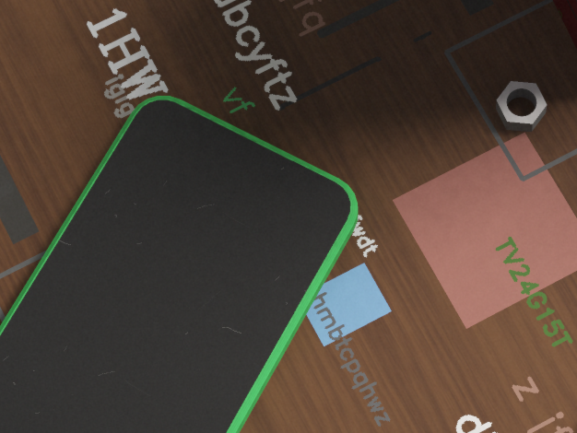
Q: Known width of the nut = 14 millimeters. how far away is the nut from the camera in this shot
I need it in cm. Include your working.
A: True size ≈ 1.4 cm (given)
Opposite edges: (496, 104), (545, 108)
Size in the image = √((545 - 496)² + (108 - 104)²) = 49 px
Focal length ≈ 2300 px
Distance = focal length · true size / size in the image = 2300 · 1.4 / 49 = 65.7 cm
